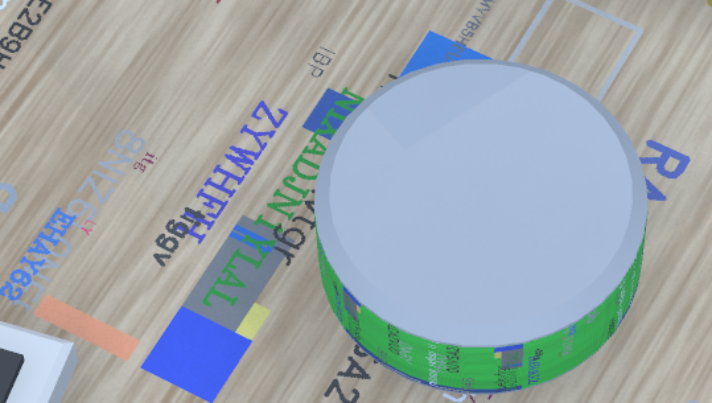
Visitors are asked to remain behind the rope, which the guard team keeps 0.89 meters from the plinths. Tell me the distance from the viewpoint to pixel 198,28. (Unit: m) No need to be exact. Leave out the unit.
0.79
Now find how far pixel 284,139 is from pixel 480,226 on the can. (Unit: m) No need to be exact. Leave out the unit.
0.08
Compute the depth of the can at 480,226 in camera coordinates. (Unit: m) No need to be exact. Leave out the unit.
0.71
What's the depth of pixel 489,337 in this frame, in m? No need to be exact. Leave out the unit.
0.7
